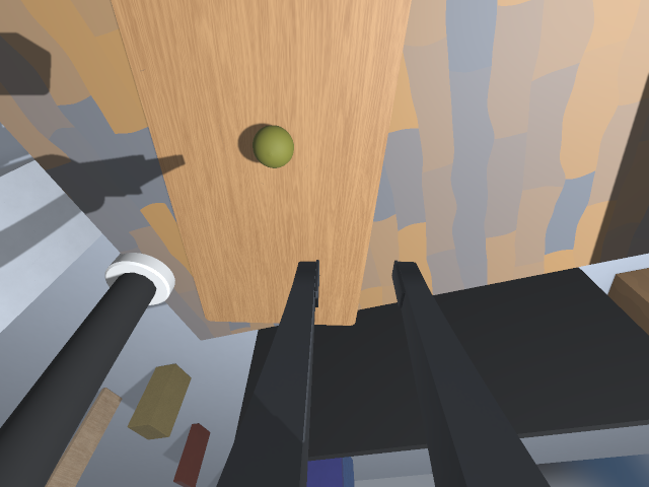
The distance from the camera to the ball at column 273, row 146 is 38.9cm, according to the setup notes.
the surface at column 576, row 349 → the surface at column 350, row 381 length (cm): 57.4
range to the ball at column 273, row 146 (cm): 38.9
